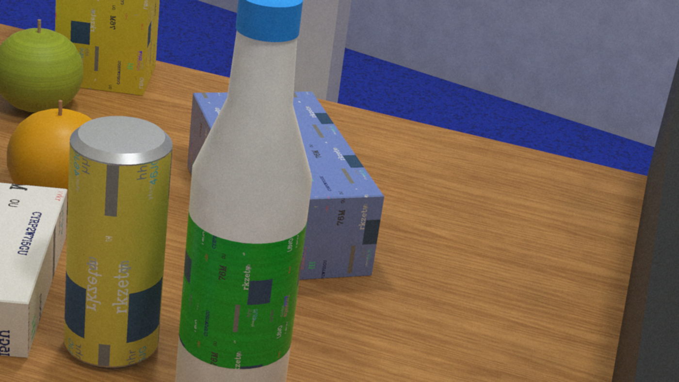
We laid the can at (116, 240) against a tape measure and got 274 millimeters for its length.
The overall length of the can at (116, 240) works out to 274 millimeters.
